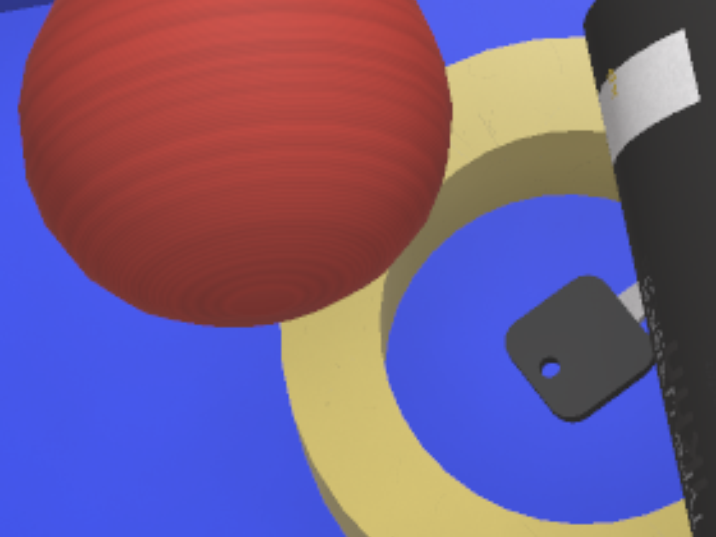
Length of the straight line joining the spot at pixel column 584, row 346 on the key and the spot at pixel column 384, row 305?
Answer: 4.2 centimeters
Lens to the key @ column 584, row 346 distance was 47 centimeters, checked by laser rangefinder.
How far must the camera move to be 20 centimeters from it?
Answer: 27 centimeters
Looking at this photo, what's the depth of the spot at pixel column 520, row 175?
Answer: 50.4 centimeters
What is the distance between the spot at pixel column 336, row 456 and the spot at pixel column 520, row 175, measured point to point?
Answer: 7 centimeters
